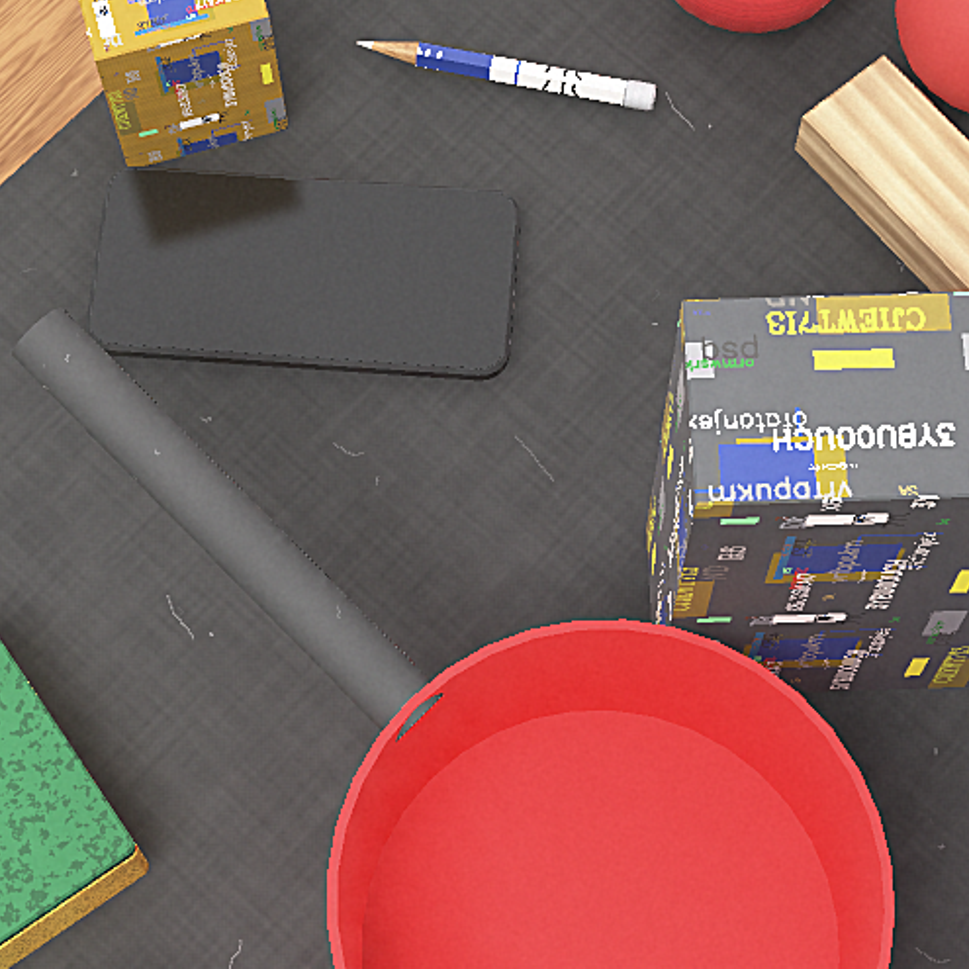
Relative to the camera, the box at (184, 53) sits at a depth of 89.6 cm.
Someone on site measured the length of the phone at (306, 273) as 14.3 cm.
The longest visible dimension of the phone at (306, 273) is 14.3 cm.
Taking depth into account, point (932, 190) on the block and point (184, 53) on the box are 25.3 cm apart.
